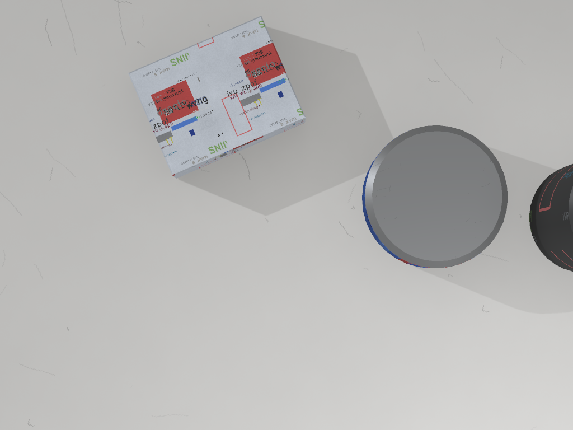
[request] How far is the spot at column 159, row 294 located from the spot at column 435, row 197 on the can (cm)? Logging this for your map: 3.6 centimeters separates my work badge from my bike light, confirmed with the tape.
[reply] They're about 17.9 centimeters apart.
